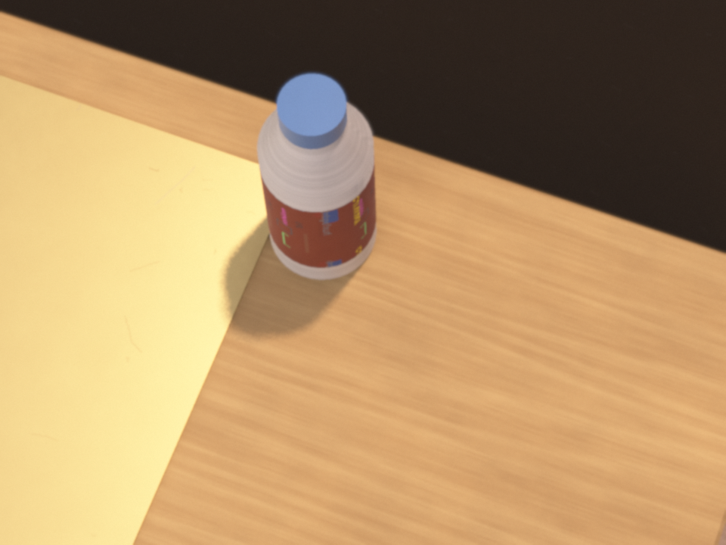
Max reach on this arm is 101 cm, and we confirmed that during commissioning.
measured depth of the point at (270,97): 192 cm
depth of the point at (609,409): 98 cm
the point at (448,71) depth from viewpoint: 174 cm
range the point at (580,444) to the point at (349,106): 19 cm
